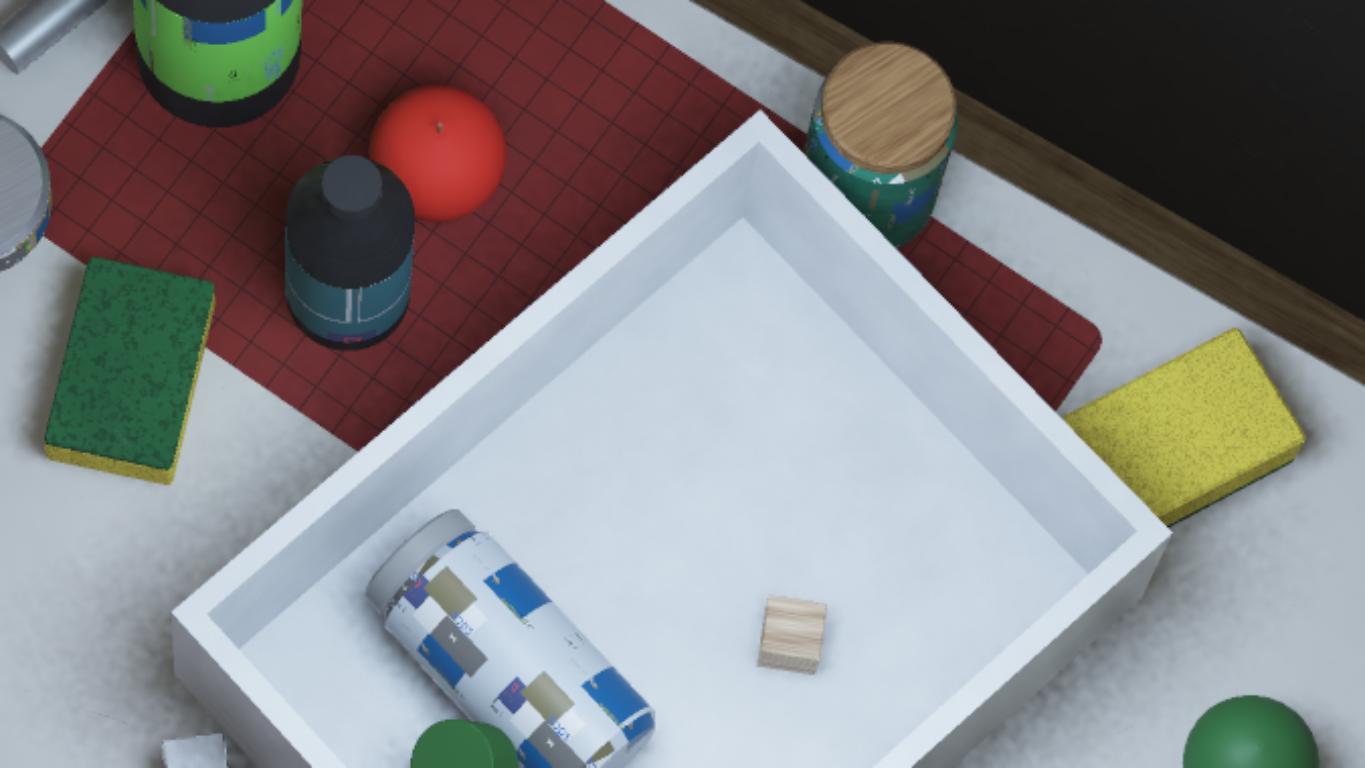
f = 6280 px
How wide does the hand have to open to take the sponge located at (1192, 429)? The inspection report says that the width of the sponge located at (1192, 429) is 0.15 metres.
0.15 metres
